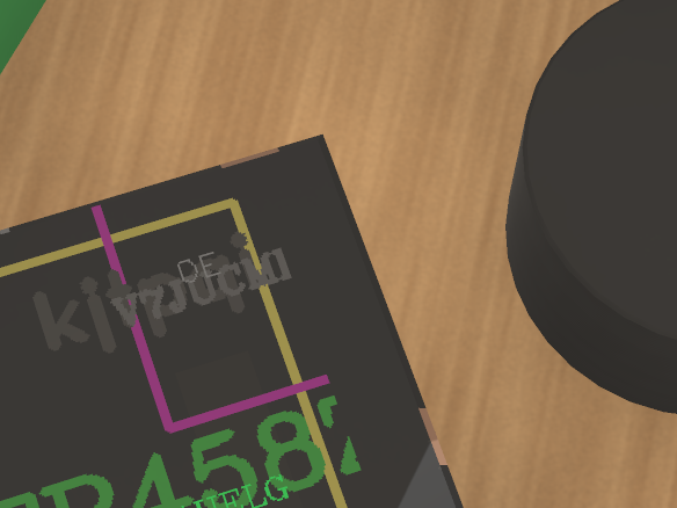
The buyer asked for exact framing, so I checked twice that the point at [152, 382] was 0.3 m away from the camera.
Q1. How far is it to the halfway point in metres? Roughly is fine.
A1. 0.15 m.

